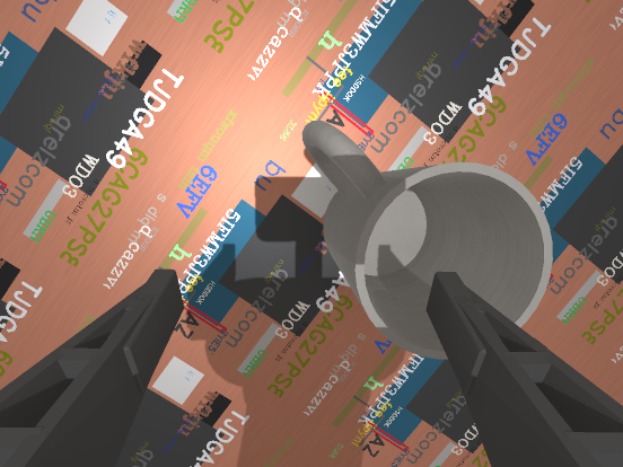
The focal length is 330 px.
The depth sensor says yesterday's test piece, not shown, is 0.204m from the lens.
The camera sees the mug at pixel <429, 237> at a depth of 0.201m.
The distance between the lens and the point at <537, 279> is 0.115m.
